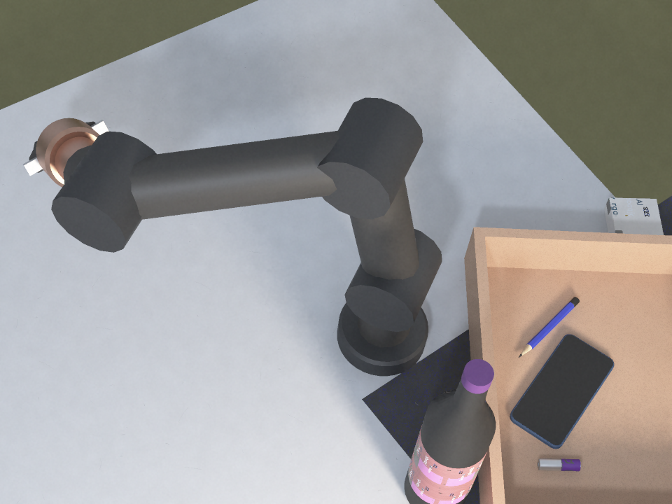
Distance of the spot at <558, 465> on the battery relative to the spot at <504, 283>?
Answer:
~26 cm
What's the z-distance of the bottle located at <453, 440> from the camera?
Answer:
~128 cm
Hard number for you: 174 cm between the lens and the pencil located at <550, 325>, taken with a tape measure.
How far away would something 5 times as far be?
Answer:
870 cm
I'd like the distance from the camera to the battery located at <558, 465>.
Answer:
~162 cm
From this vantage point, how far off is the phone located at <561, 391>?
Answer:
~169 cm
